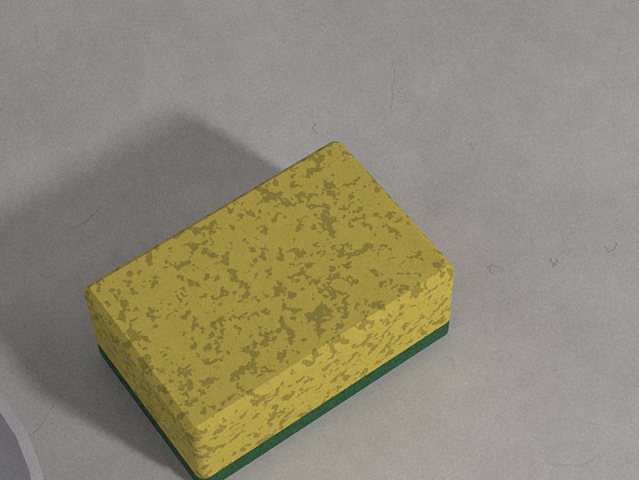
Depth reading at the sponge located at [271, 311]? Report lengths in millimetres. Around 444mm.
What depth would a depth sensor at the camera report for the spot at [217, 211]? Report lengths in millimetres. Around 462mm.
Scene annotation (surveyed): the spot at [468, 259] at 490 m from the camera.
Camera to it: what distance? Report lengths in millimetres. 490 m can't be right. It looks like about 494mm.
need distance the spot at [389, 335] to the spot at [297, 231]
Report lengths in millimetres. Around 38mm.
